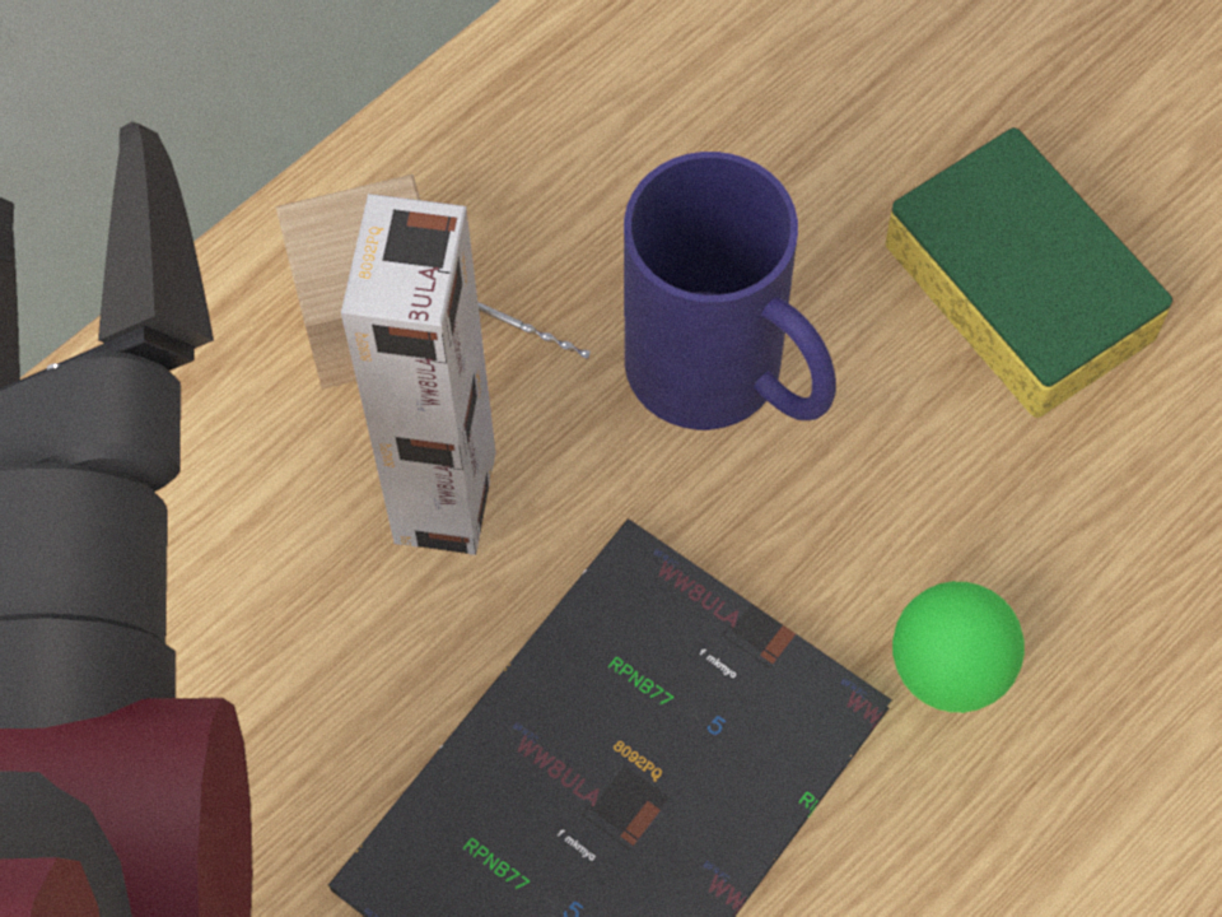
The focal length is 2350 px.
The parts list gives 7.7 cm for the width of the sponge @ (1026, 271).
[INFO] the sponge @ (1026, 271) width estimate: 7.7 cm
